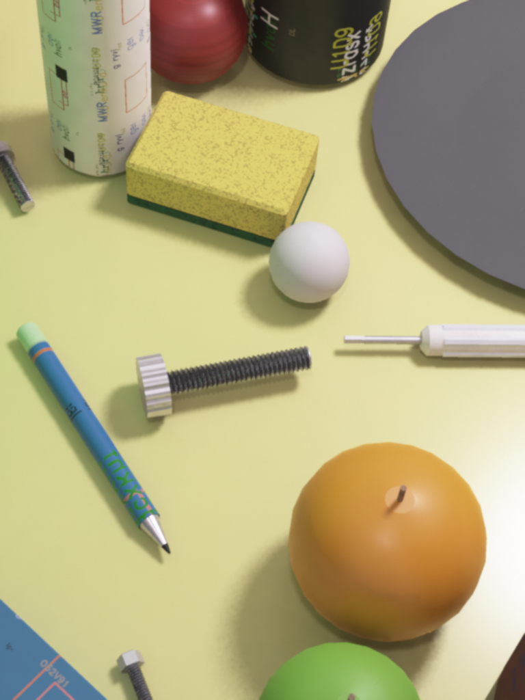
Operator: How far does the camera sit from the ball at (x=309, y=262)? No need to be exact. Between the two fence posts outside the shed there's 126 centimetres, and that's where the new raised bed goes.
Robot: about 65 centimetres
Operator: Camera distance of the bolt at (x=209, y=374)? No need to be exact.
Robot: about 63 centimetres
